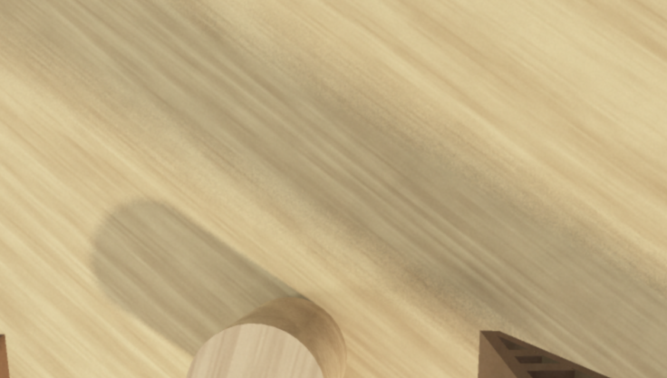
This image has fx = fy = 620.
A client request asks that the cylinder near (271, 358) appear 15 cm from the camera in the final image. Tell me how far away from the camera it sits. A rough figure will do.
20 cm.
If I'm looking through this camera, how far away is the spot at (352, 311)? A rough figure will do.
25 cm.
